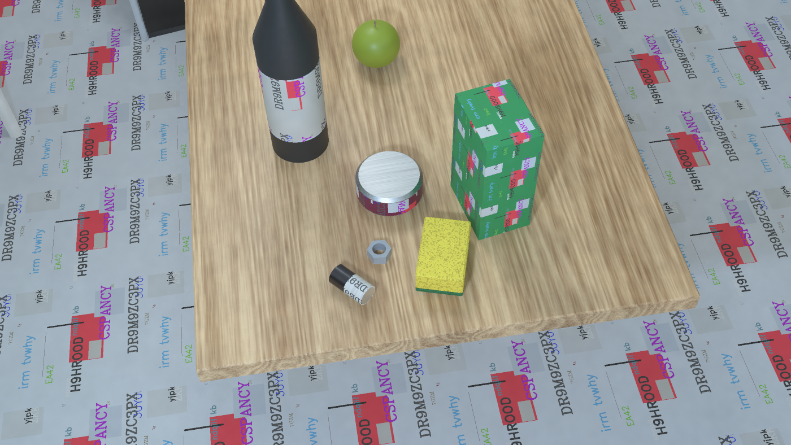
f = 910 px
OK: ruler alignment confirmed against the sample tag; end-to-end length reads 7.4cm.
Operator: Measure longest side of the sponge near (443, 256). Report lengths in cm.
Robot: 9.2
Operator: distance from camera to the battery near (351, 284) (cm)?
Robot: 105.7
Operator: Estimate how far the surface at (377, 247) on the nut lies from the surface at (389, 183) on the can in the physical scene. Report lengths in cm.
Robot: 8.3
